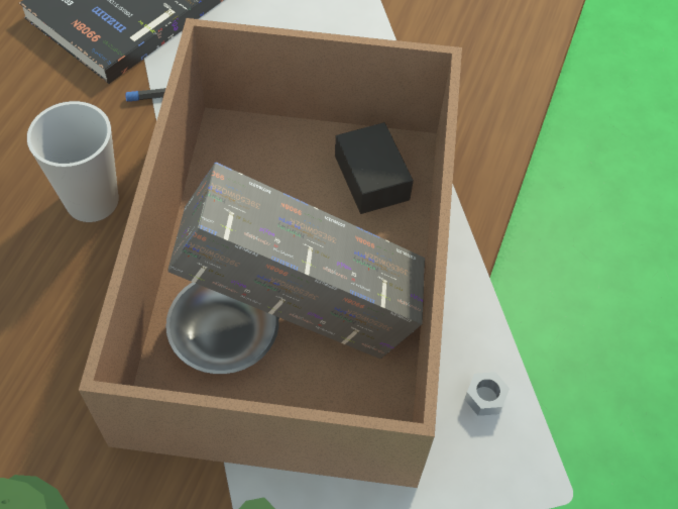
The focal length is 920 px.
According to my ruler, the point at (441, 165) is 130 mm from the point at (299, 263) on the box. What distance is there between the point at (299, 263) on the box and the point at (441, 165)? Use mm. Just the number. 130
